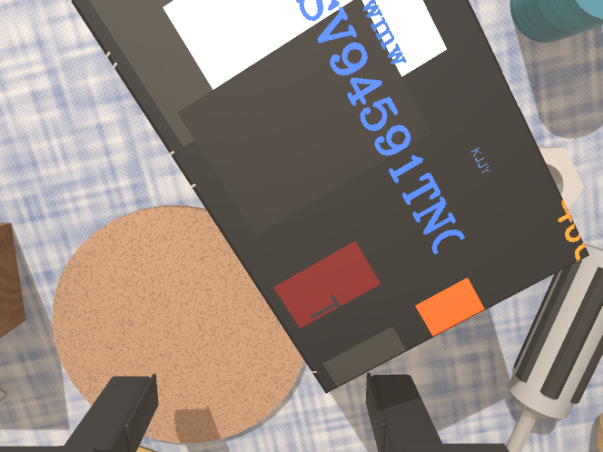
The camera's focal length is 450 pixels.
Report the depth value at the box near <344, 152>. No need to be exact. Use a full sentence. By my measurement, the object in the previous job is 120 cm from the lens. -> Relative to the camera, the box near <344, 152> sits at a depth of 8 cm.
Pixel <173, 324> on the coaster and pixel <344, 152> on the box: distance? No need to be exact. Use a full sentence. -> From pixel <173, 324> on the coaster to pixel <344, 152> on the box it is 11 cm.
